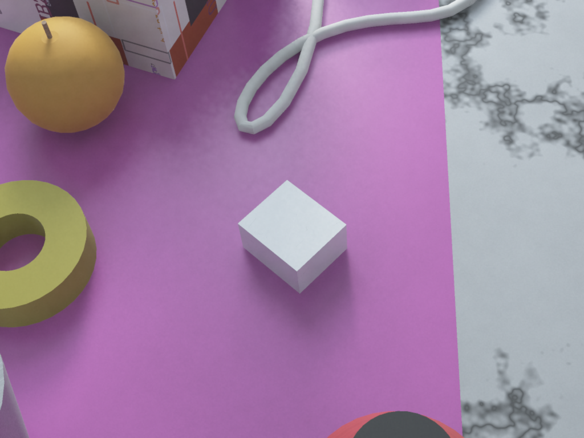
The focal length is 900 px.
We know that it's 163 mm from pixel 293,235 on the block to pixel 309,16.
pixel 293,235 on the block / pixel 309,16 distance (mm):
163
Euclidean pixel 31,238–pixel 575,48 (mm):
307
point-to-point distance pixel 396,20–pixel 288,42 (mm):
62
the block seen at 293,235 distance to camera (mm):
417
